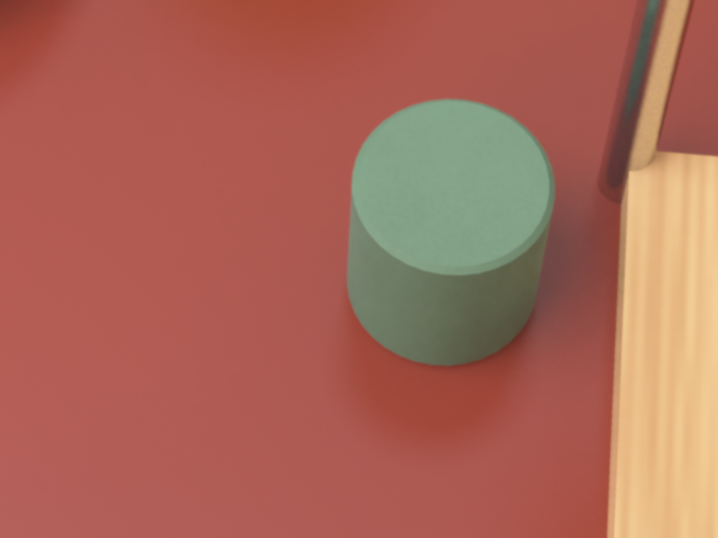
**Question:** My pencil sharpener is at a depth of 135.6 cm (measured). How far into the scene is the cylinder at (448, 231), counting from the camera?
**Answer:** 48.8 cm.

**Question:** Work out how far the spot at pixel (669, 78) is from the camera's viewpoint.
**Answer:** 49.8 cm.

